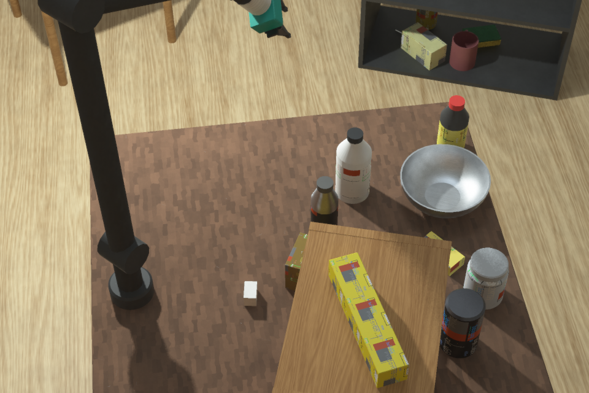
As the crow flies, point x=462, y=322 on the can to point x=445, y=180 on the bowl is 0.41 m.
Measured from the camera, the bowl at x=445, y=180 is 2.12 m away.
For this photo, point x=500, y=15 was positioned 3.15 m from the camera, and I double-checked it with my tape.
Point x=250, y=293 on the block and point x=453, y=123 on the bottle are 0.52 m apart.
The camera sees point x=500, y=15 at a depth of 3.15 m.
